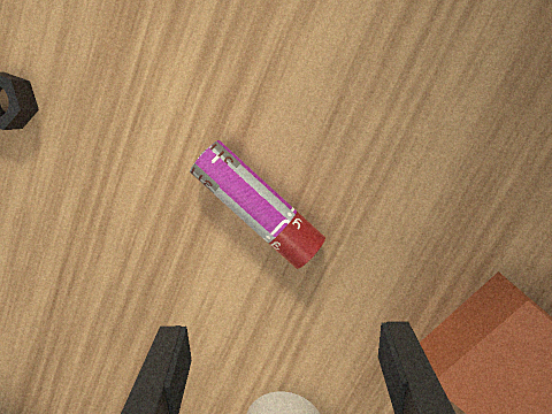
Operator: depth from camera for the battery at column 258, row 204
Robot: 19.1 cm
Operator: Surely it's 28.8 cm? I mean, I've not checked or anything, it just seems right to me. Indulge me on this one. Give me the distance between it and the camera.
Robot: 19.1 cm
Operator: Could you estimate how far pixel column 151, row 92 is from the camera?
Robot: 20.6 cm
